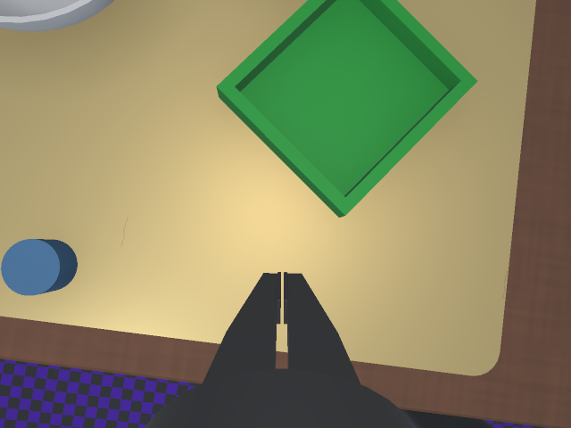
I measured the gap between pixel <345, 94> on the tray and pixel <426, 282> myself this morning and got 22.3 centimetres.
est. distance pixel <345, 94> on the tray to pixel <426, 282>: 22.3 centimetres
